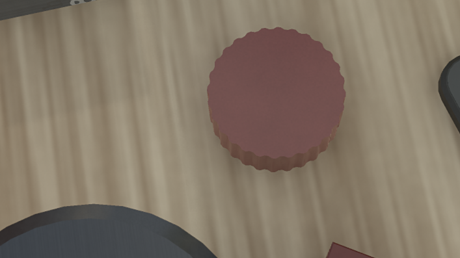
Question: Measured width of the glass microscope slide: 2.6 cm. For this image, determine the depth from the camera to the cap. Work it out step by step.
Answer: True size ≈ 4.4 cm
Opposite edges: (208, 103), (345, 95)
Size in the image = √((345 − 208)² + (103 − 95)²) = 137 px
Focal length ≈ 970 px
Distance = focal length × true size ÷ size in the image = 970 × 4.4 ÷ 137 = 31.2 cm
